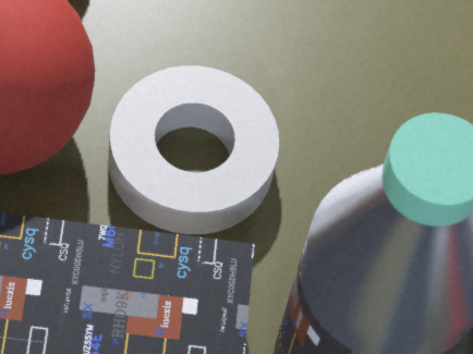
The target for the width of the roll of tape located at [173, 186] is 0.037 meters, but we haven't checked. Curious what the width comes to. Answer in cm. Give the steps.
Depth ≈ 68.9 cm
Endpoints: (110, 138), (276, 162)
Apparent size = √((276 - 110)² + (162 - 138)²) = 168 px
Focal length ≈ 1750 px
Real size = depth × apparent size / focal length = 68.9 × 168 / 1750 = 6.6 cm
